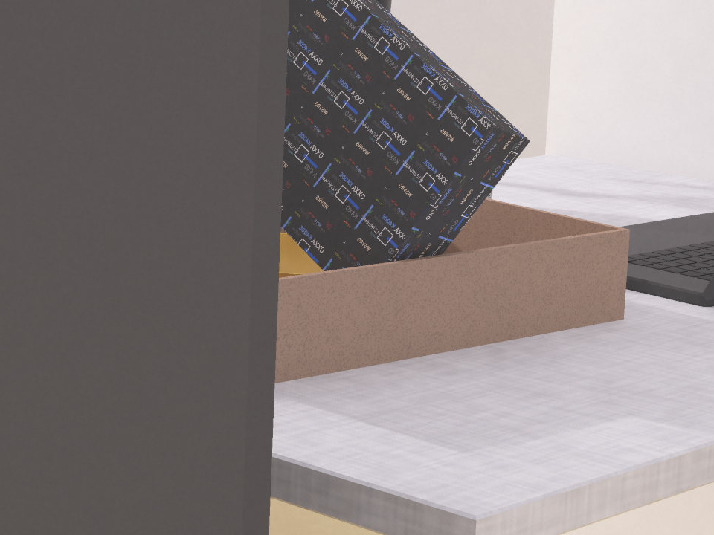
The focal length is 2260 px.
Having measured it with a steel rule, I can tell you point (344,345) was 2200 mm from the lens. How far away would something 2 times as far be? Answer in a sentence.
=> That would be 4400 mm.
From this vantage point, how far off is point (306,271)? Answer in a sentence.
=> The z-distance from the camera to point (306,271) is 2524 mm.
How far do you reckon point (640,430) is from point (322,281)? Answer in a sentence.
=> A straight line from point (640,430) to point (322,281) would be 342 mm long.
